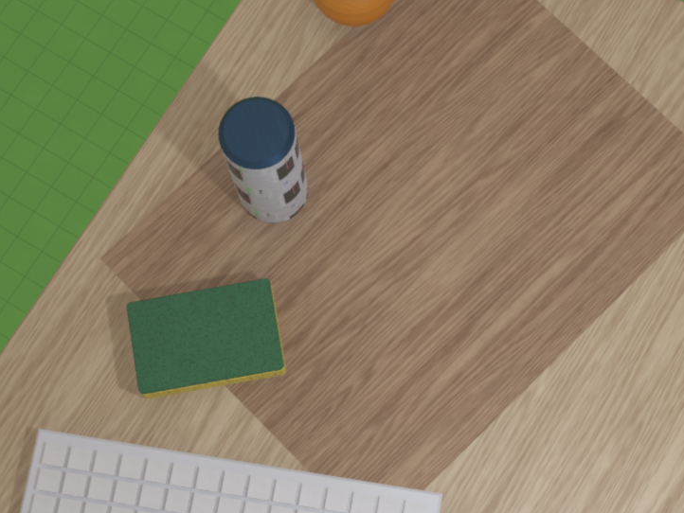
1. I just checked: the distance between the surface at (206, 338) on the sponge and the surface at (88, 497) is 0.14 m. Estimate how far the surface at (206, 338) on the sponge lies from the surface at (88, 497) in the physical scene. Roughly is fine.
0.14 m.
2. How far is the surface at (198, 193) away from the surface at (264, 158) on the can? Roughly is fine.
0.15 m.
